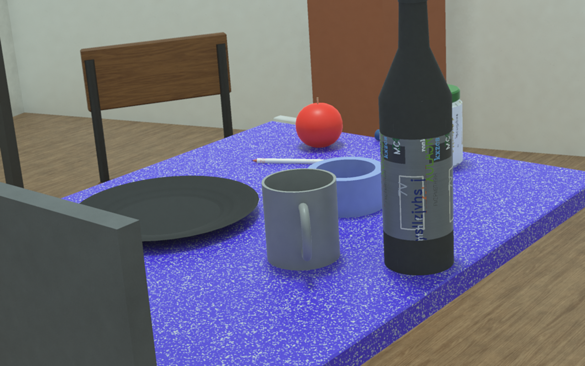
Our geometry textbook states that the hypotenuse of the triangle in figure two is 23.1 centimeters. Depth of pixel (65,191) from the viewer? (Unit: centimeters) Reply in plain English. I'd estimate 429.3cm.
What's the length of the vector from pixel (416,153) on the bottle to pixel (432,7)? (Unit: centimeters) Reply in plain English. Around 265.8cm, point to point.
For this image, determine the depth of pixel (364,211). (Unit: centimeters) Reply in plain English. The depth is 122.6cm.
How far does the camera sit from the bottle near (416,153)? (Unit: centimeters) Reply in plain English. I'd say 100.6cm.
